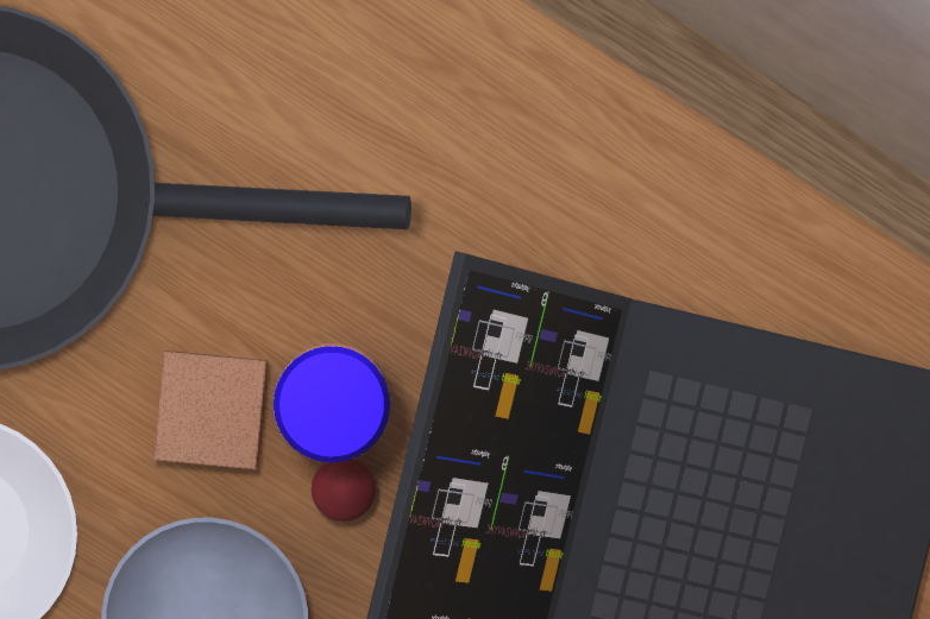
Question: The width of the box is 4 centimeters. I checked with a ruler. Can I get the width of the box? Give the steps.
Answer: Actual size = 4.0 cm (from the question)
There's nothing to calculate: the width is 4.0 cm.
